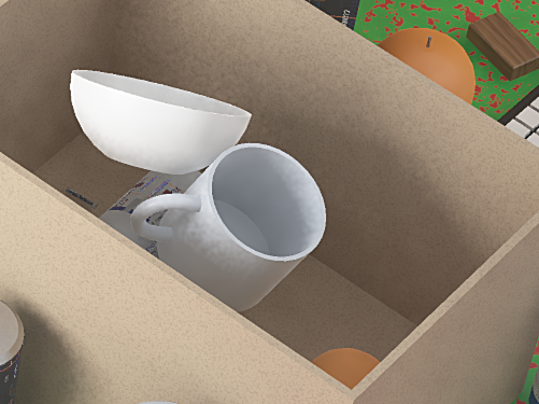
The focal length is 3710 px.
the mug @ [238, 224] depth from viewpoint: 2.5 m
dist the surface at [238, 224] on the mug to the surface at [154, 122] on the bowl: 0.14 m
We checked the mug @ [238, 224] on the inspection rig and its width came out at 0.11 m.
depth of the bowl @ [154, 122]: 2.46 m
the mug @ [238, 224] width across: 0.11 m
